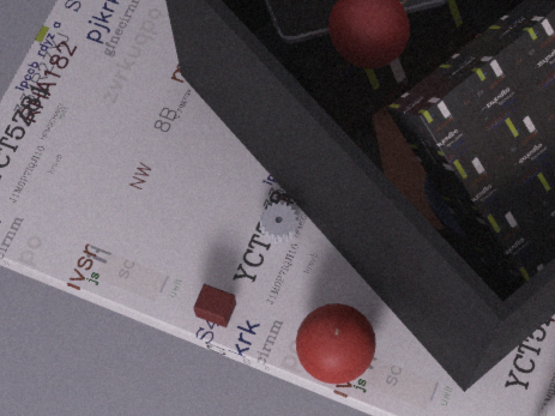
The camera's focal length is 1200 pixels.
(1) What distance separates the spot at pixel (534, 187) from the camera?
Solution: Roughly 923 millimetres from the viewpoint.
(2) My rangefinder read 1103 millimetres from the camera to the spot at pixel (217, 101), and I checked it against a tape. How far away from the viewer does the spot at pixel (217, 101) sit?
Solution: The depth is 1103 millimetres.
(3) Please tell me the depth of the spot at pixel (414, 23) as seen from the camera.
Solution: That's 1092 millimetres.
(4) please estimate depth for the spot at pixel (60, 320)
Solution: It's 1954 millimetres away.
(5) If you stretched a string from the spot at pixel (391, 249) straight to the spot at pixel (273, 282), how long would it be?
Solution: I get 165 millimetres.
